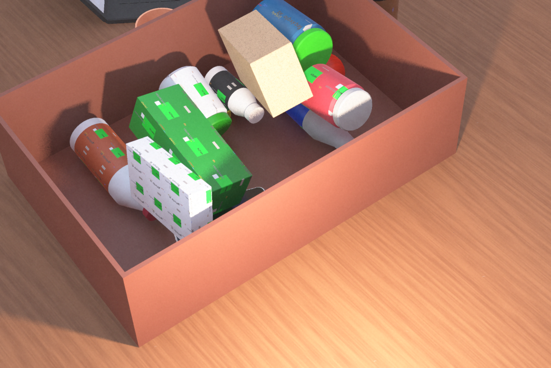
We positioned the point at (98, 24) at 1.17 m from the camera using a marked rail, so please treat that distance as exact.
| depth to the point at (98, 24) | 1.17 m |
